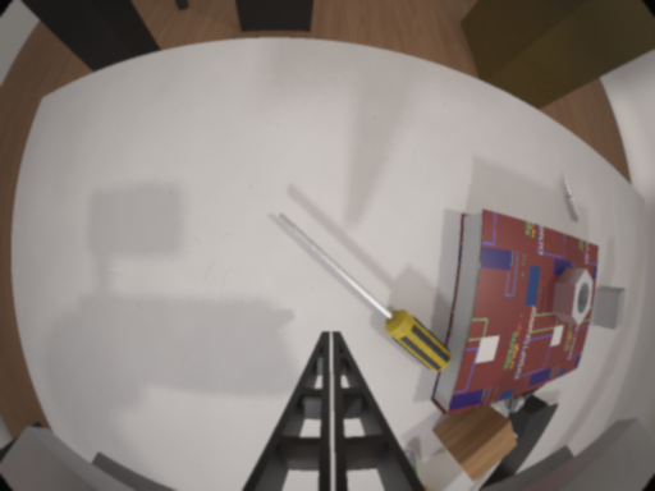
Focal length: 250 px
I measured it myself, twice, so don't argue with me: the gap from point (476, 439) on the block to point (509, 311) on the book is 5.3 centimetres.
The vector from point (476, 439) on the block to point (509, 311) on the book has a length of 5.3 centimetres.
